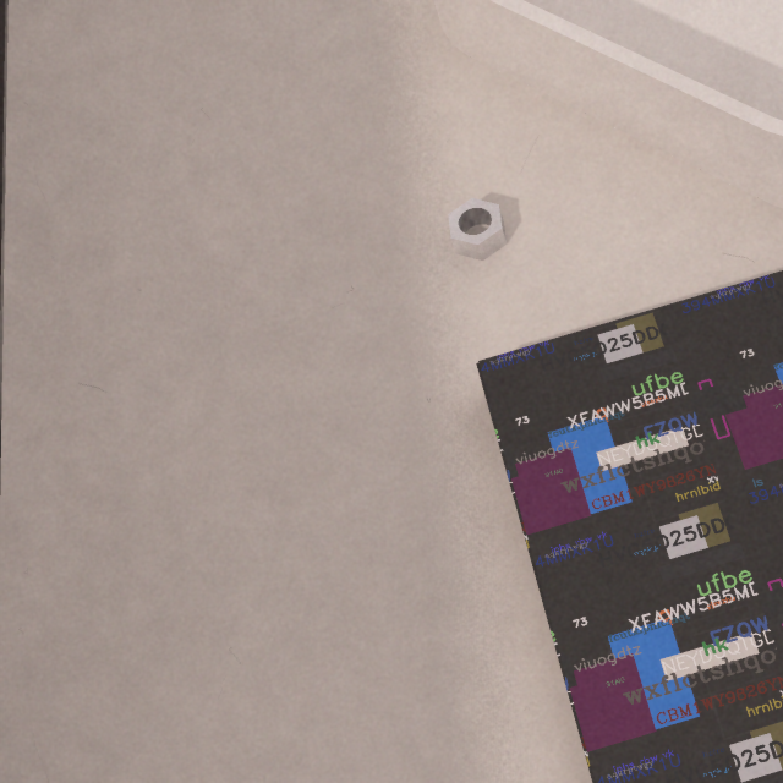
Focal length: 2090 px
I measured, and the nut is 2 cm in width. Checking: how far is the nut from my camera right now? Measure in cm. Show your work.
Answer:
True span ≈ 2.0 cm, as given
Edges: (451, 232), (503, 226)
Span in the image = sqrt((503 - 451)^2 + (232 - 226)^2) = 52 px
Depth = focal length * true span / span in the image = 2090 * 2.0 / 52 = 80.4 cm
